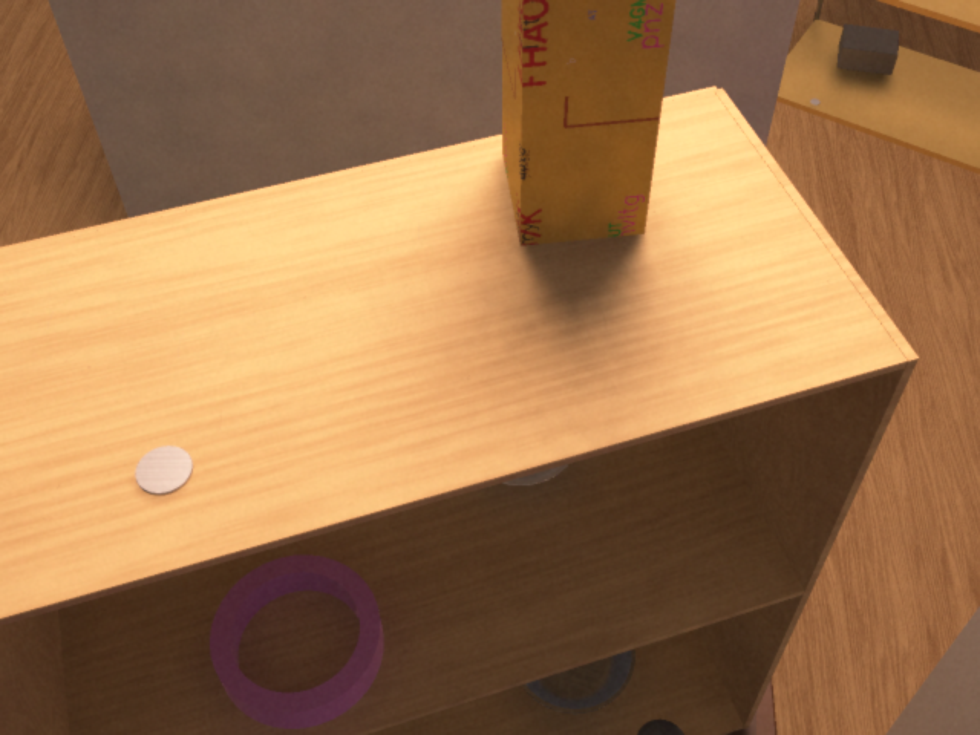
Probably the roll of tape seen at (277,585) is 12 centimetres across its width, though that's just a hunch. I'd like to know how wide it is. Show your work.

Distance from the camera ~ 64.9 cm
Edge pixels: (220, 680), (376, 602)
Size in pixels = sqrt((376 - 220)**2 + (680 - 602)**2) = 174 px
Focal length ~ 1120 px
Actual size = distance from the camera * size in pixels / focal length = 64.9 * 174 / 1120 = 10.1 cm
